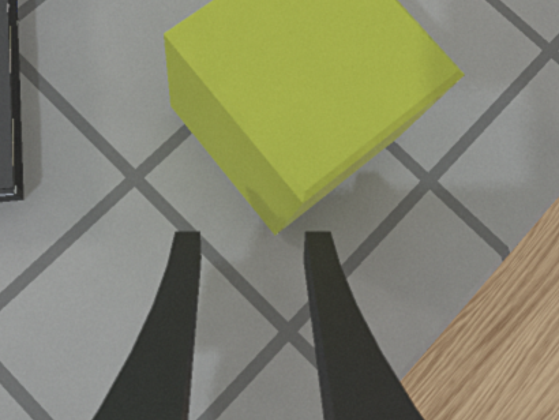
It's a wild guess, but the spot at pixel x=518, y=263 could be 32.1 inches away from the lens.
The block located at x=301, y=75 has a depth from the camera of 4.9 inches.
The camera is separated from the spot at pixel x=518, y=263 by 41.2 inches.
